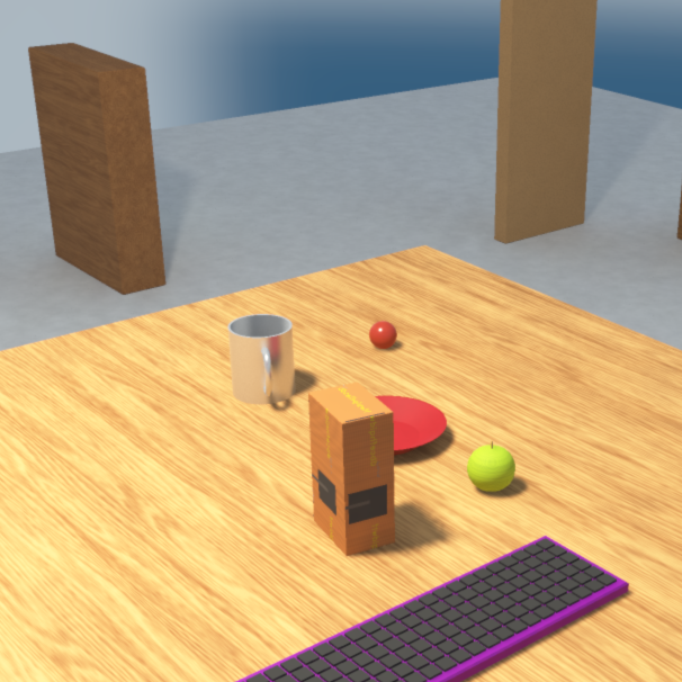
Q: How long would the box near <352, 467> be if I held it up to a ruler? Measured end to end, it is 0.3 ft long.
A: 0.3 ft
